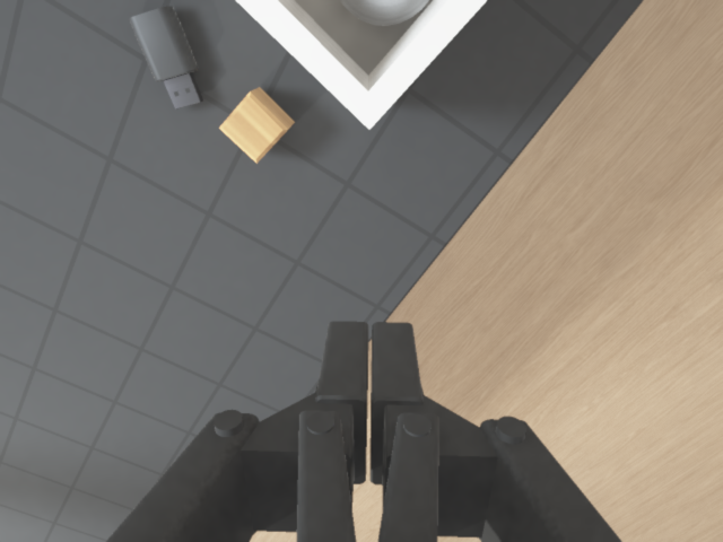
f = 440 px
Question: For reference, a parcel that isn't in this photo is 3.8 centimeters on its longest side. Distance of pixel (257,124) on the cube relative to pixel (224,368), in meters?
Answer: 0.154

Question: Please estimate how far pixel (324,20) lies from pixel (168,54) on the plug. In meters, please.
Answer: 0.065

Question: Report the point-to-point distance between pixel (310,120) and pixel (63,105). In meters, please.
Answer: 0.111

